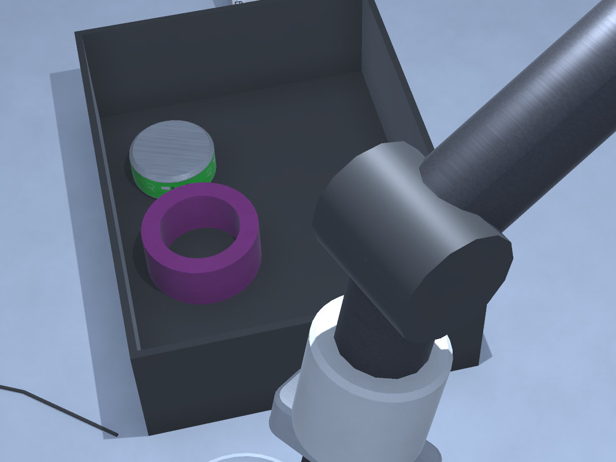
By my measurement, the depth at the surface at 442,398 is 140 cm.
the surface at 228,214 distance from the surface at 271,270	8.4 cm
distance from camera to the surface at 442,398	140 cm
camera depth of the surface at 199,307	148.2 cm
